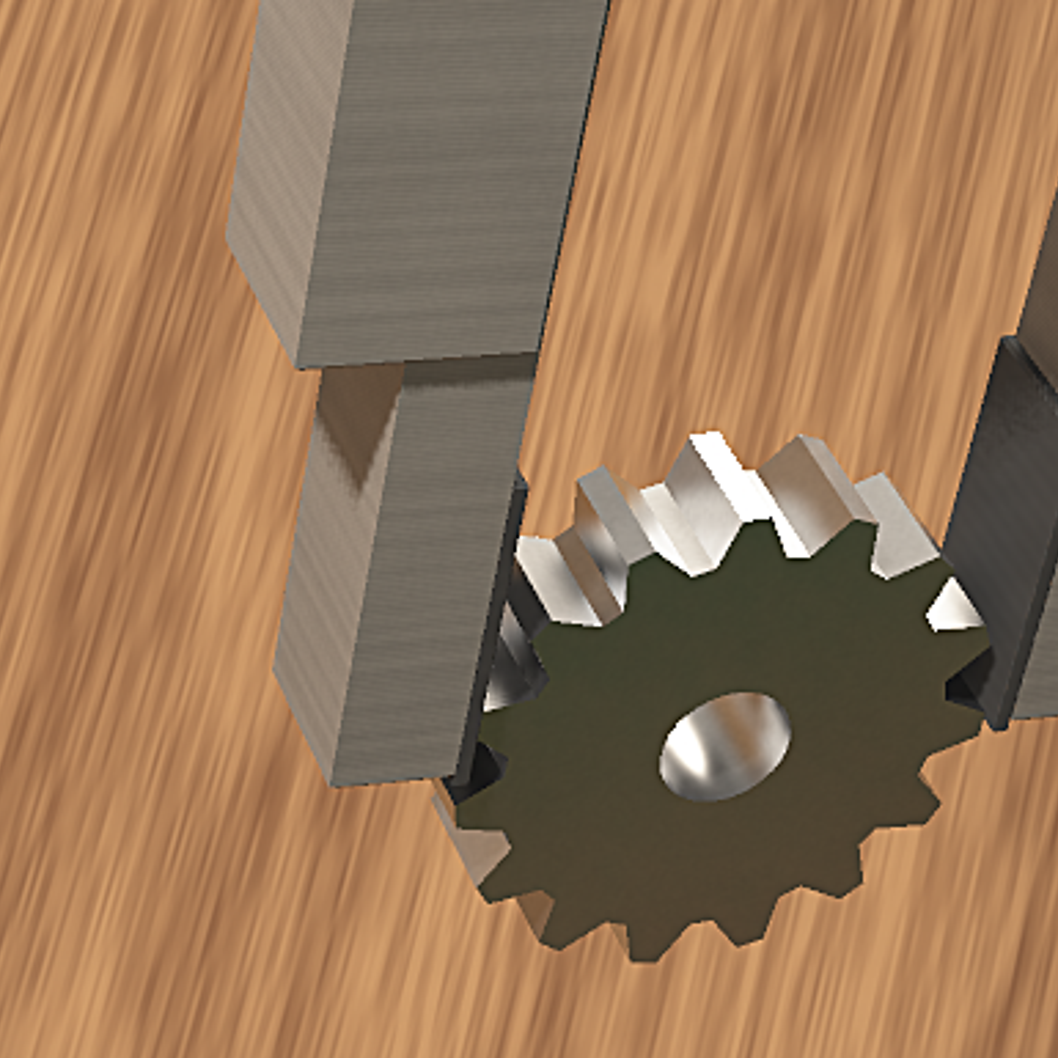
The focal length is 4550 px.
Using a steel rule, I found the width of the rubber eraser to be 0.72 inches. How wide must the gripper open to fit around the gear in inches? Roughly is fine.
2 inches
